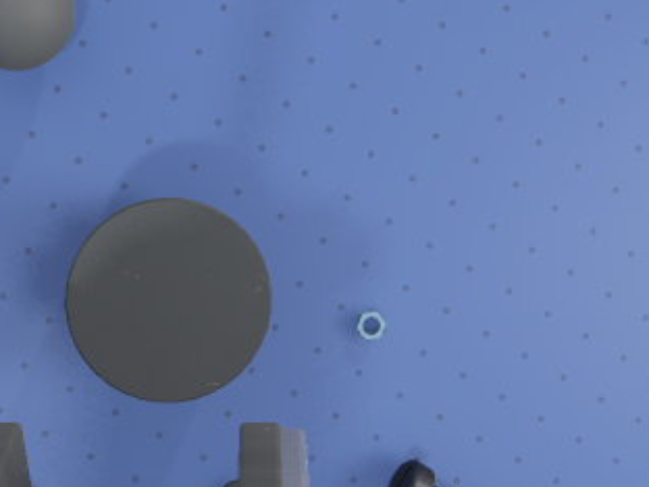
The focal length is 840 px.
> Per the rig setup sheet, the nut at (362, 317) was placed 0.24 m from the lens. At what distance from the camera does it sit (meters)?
The answer is 0.24 m.
